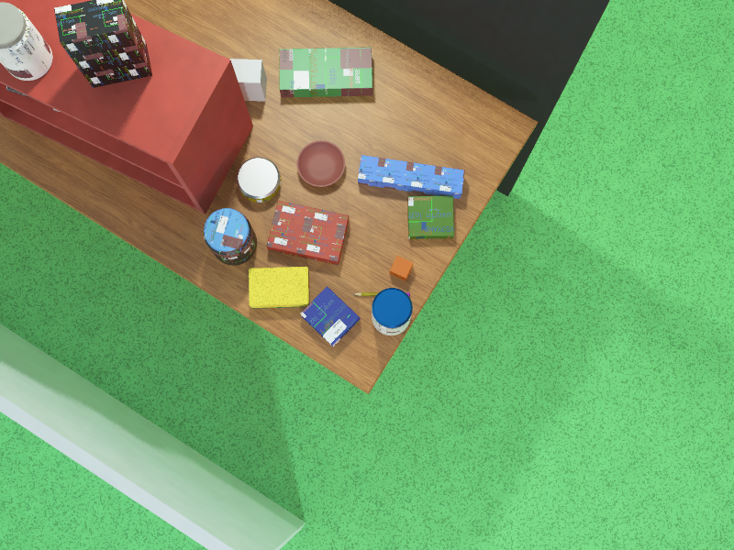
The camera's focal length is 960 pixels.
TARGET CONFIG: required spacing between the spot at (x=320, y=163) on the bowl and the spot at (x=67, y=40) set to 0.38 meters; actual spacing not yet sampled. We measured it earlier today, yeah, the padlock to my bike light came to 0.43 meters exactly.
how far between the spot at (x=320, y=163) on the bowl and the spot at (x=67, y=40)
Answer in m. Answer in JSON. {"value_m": 0.6}
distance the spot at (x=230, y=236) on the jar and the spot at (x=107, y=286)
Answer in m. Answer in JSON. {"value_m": 0.94}
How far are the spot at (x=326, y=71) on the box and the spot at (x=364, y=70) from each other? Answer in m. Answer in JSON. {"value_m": 0.08}
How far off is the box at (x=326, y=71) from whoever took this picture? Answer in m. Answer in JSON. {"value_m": 1.89}
